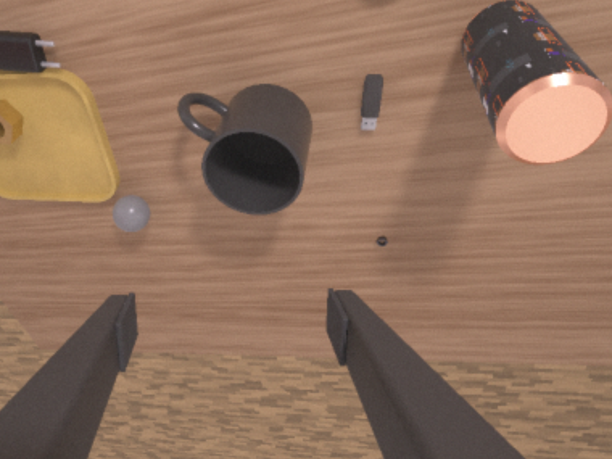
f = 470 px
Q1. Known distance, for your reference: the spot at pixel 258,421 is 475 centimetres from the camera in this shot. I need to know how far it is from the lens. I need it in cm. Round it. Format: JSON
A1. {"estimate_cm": 475}

